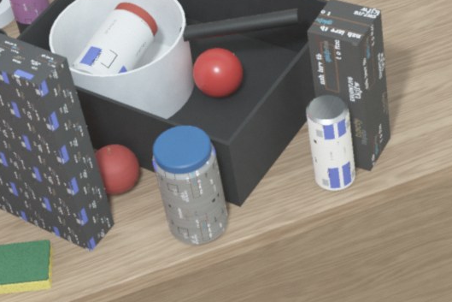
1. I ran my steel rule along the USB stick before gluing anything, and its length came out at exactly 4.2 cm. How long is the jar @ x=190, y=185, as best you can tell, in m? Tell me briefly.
around 0.16 m
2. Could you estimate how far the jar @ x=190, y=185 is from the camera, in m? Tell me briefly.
Around 1.67 m.
